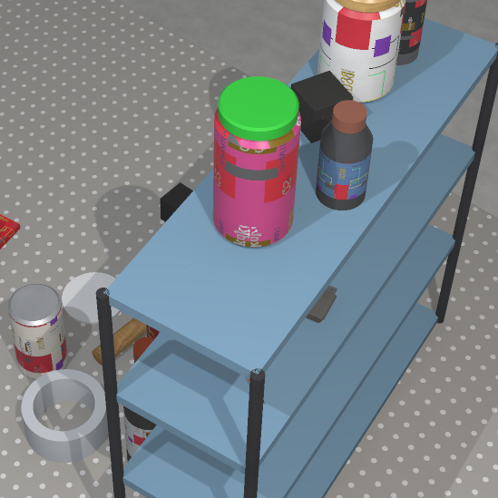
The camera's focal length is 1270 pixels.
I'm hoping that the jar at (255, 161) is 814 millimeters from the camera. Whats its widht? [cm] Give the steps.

Distance ≈ 109.7 cm
Edges: (214, 160), (297, 162)
Span in pixels = sqrt((297 - 214)^2 + (162 - 160)^2) = 83 px
Real span = distance * span in pixels / focal length = 109.7 * 83 / 1270 = 7.2 cm
